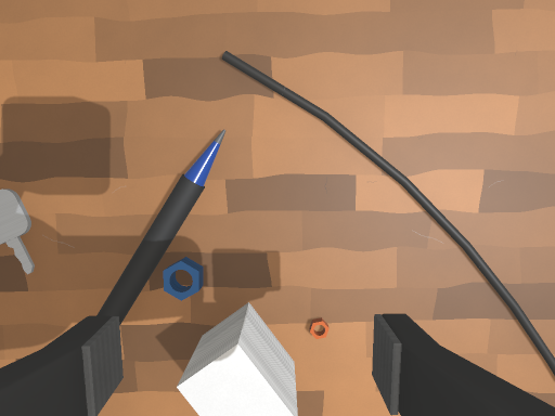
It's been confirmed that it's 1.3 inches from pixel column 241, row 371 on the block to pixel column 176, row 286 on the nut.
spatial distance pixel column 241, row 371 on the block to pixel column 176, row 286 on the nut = 1.3 inches
